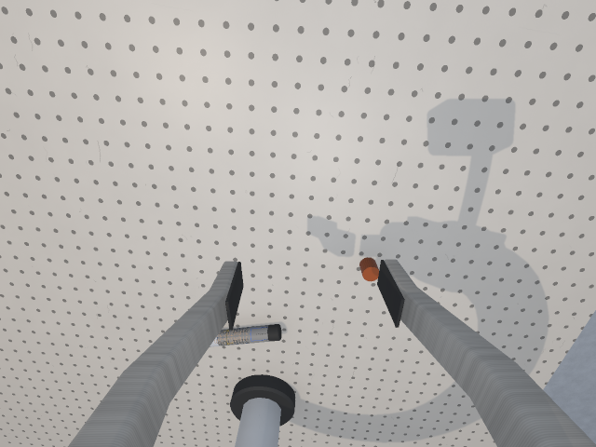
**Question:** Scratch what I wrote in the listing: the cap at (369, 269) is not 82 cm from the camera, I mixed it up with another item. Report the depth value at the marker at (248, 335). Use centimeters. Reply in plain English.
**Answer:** The depth is 32.3 cm.

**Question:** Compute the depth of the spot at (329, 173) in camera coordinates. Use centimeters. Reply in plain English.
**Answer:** Somewhere near 25.6 cm.

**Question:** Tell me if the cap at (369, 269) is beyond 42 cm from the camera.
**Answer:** No.

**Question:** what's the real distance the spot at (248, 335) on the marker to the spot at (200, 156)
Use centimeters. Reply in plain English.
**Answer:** The distance is about 20.9 cm.

